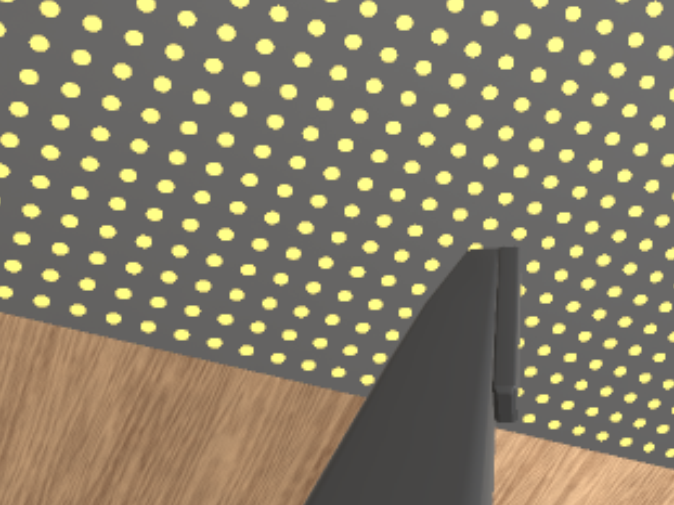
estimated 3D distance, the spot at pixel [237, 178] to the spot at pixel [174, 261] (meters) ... 0.046
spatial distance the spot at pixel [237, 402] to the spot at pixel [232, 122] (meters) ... 0.991
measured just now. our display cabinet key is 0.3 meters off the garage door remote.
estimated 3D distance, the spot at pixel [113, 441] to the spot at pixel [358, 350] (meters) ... 0.981
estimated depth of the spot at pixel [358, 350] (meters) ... 0.465
